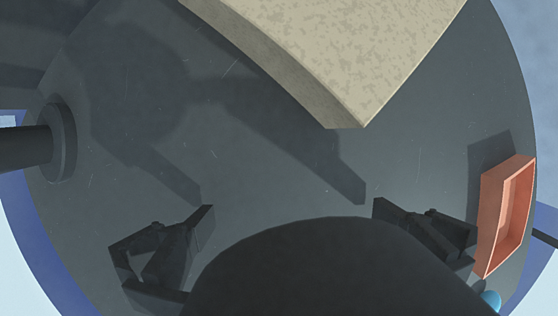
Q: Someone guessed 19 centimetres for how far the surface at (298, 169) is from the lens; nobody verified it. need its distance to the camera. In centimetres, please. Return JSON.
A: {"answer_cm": 13.8}
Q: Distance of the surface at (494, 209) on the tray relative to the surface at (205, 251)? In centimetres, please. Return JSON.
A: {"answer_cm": 27.5}
